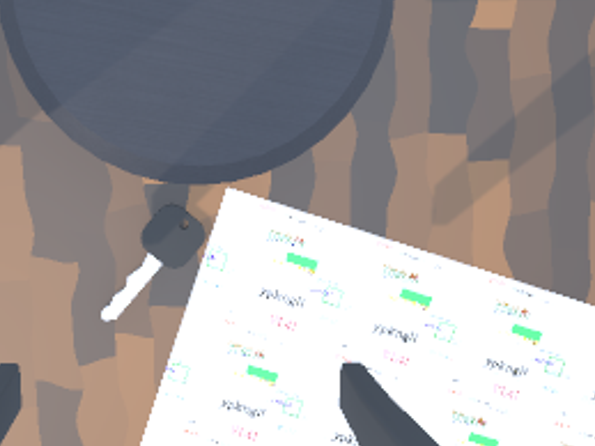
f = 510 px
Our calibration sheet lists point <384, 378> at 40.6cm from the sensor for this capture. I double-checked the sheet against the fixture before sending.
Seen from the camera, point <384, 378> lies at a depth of 40.6cm.
